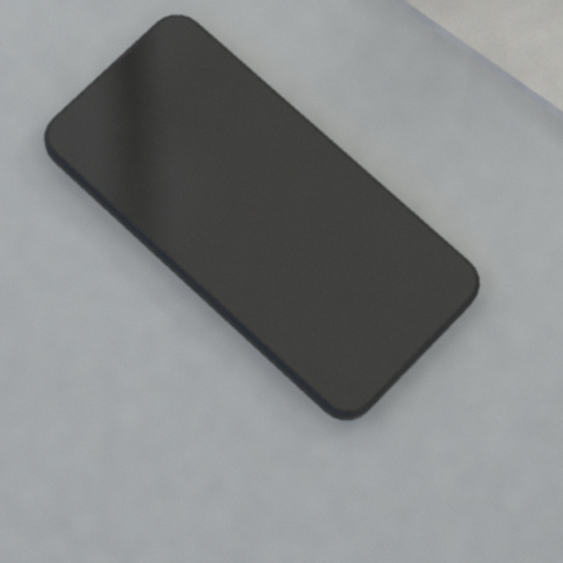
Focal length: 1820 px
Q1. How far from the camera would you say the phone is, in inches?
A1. Approximately 25.4 inches

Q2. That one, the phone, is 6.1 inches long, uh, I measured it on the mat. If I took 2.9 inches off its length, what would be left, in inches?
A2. 3.2 inches

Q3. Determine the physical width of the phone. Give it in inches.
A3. Approximately 3 inches

